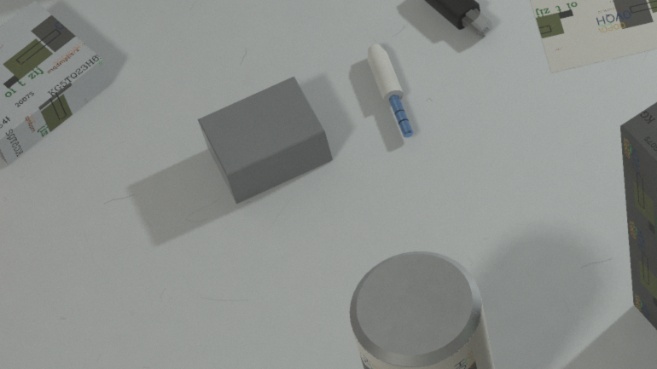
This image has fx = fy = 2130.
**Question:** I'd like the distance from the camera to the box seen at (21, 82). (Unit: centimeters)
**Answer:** 129.3 centimeters

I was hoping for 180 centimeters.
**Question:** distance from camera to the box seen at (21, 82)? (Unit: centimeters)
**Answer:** 129.3 centimeters

